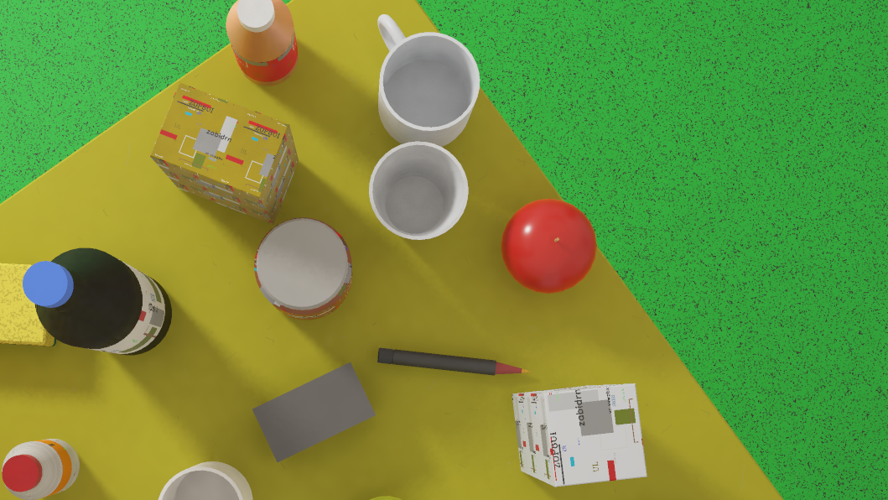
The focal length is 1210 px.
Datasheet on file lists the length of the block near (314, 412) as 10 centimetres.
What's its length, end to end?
10 centimetres
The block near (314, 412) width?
5.4 centimetres
